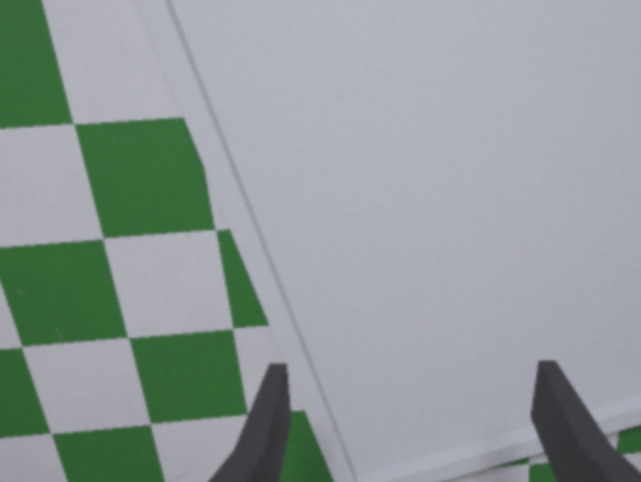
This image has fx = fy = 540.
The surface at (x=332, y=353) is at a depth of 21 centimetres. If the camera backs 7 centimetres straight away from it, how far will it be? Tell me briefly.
That comes to 28 centimetres.

